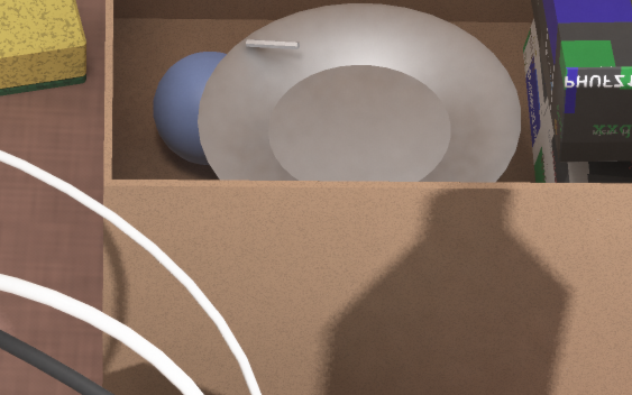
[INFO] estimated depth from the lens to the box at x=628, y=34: 176 centimetres
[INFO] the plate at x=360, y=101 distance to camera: 183 centimetres
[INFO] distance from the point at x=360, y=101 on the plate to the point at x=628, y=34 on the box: 17 centimetres
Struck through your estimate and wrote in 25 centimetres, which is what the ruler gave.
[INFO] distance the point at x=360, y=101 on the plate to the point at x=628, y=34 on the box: 25 centimetres
